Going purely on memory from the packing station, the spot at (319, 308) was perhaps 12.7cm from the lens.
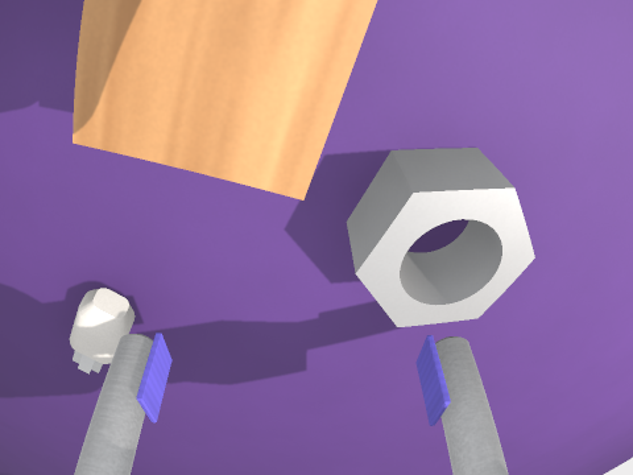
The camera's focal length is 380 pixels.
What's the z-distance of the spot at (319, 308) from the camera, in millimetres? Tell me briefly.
Close to 117 mm.
